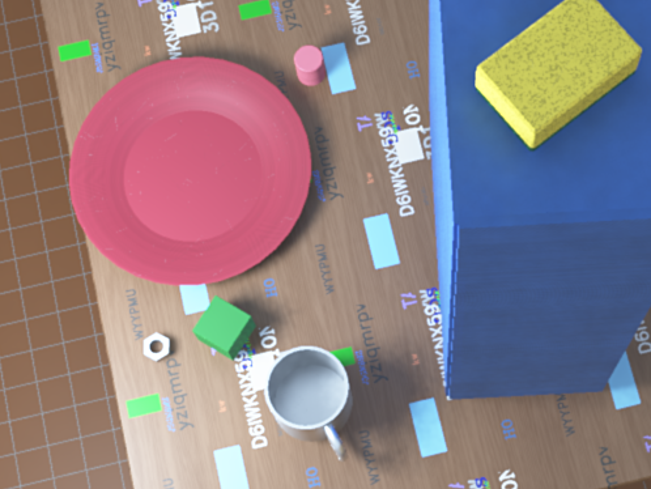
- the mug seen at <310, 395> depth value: 1.589 metres
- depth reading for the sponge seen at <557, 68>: 0.983 metres
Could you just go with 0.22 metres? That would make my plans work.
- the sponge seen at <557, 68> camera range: 0.983 metres
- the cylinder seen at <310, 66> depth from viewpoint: 1.656 metres
